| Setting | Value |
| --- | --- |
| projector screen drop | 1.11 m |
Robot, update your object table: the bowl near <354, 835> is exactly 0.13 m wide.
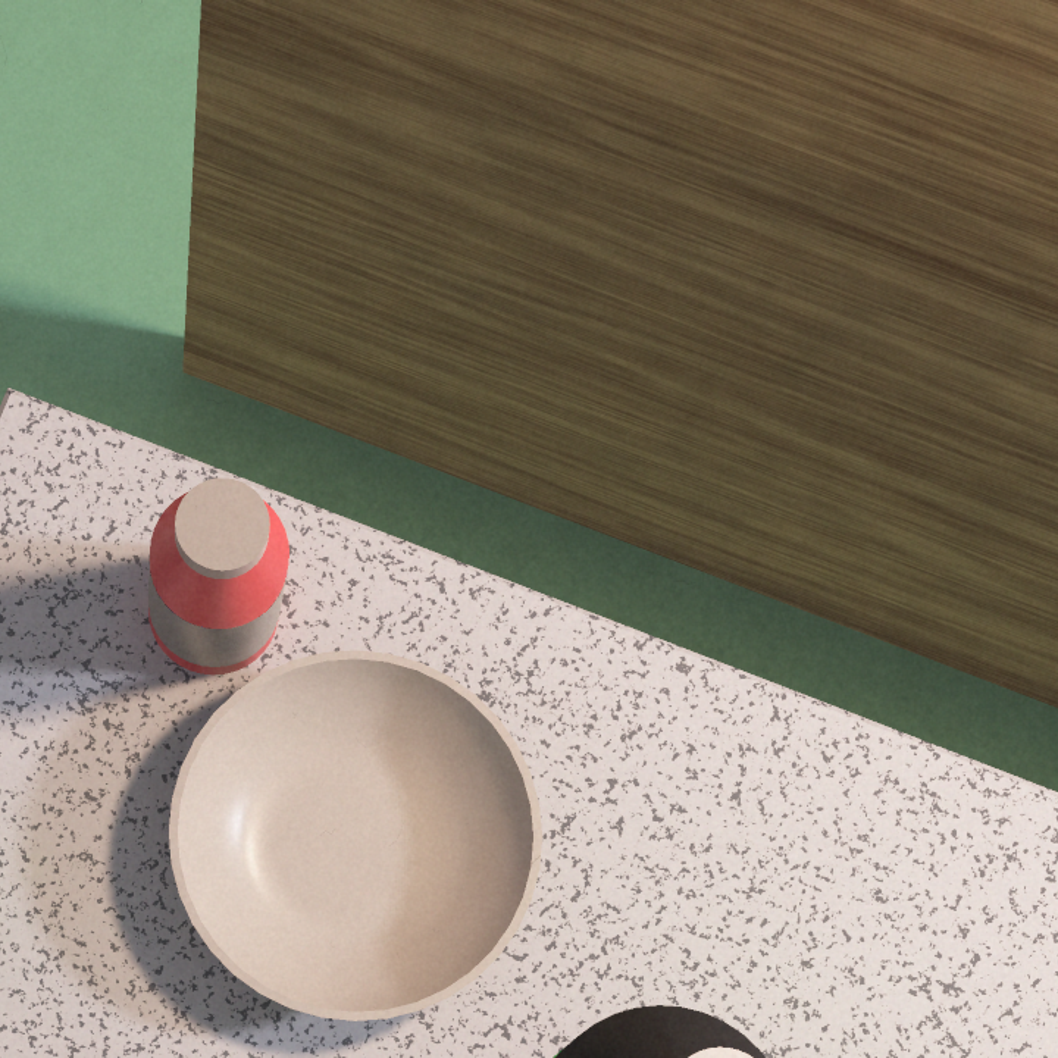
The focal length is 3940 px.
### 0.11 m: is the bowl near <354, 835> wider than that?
yes

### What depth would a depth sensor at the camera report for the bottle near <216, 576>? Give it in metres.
1.29 m

